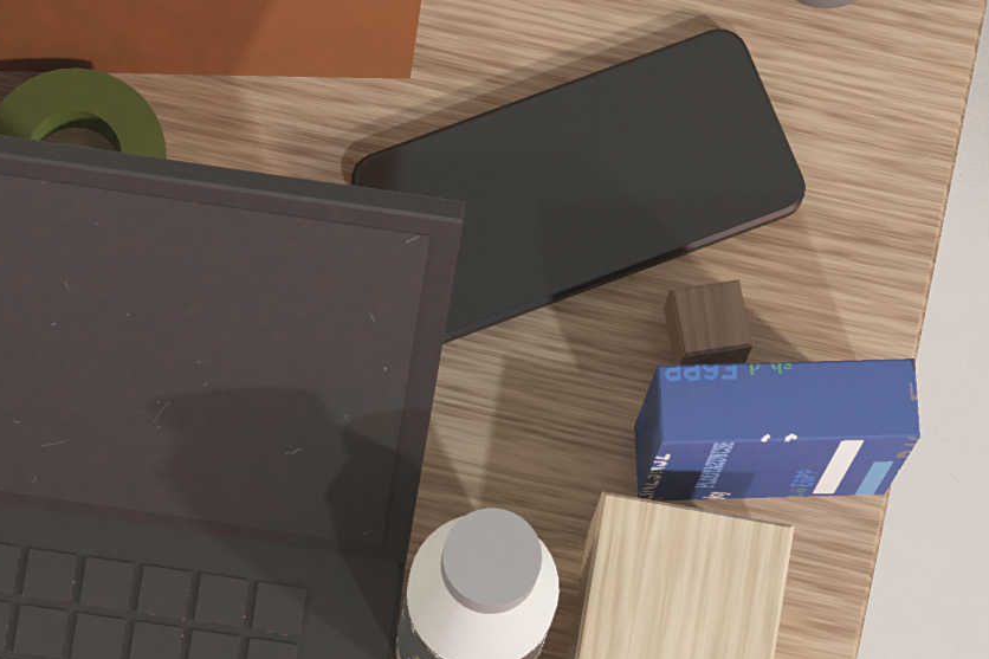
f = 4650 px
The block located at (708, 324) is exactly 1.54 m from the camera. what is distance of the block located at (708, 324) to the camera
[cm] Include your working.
Depth = 154.0 cm (your figure)
There's nothing to calculate: the depth is 154.0 cm.
